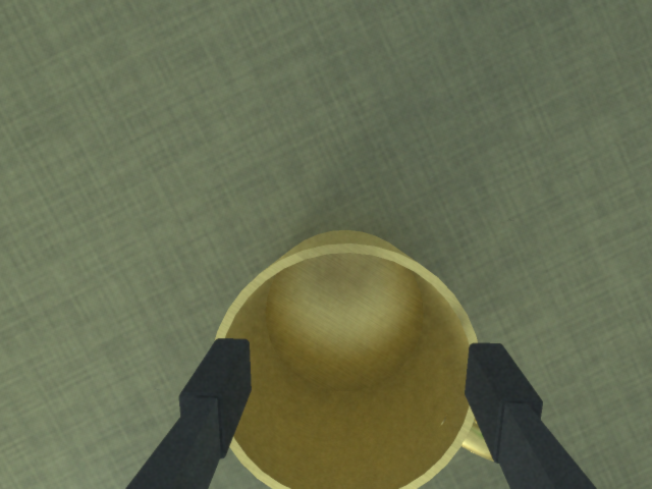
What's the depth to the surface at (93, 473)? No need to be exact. ~25 cm
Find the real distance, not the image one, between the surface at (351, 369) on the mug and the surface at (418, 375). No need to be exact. ~4 cm
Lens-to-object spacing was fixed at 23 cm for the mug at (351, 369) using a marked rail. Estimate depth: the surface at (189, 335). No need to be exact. ~24 cm
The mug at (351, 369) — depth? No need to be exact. 23 cm
